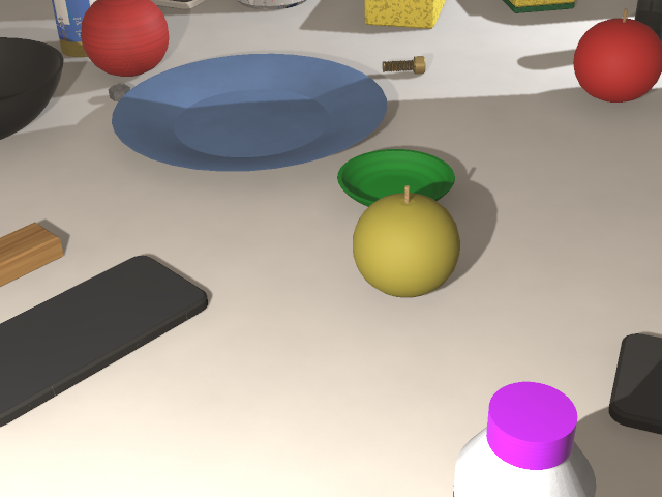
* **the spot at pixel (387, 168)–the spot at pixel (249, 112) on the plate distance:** 0.15 meters
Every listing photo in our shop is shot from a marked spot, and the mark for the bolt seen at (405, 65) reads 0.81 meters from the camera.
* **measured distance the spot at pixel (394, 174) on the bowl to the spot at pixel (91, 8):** 0.32 meters
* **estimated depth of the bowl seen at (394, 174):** 0.66 meters
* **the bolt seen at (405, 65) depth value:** 0.81 meters
